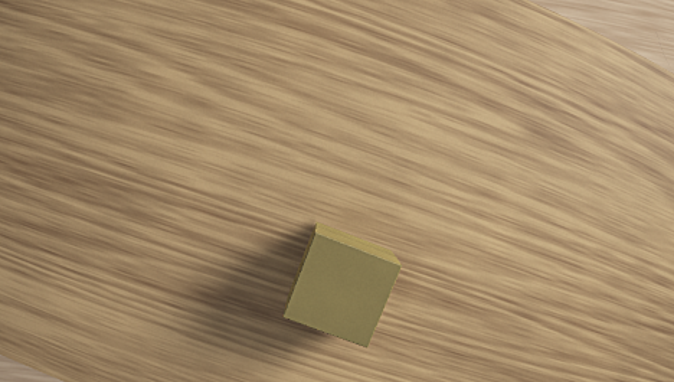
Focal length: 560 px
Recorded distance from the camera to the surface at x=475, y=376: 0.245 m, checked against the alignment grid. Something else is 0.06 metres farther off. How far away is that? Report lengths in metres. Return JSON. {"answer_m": 0.305}
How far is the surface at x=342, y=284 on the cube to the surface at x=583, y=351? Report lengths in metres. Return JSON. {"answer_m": 0.131}
